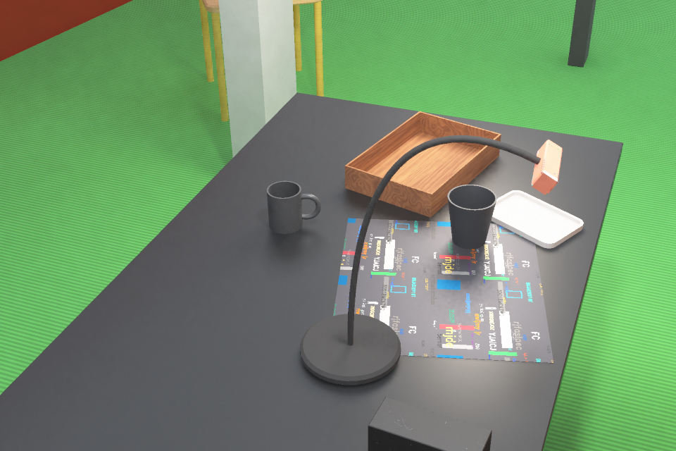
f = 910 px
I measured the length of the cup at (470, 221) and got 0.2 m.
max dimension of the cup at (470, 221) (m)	0.2
